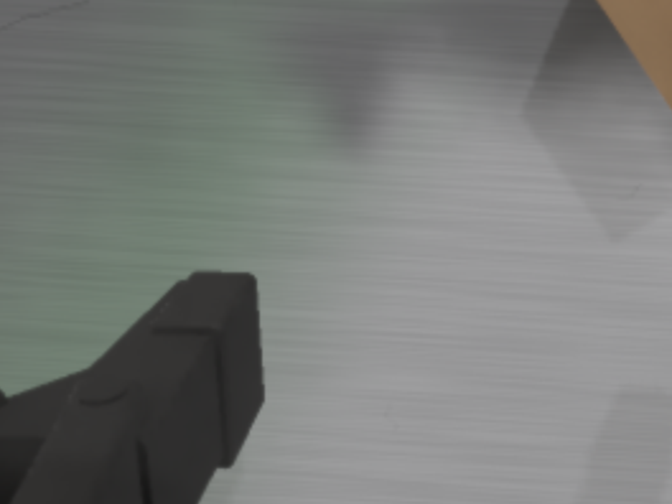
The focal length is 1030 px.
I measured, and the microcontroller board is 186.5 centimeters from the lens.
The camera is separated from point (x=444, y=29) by 16.5 centimeters.
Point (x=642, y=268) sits 17.7 centimeters from the camera.
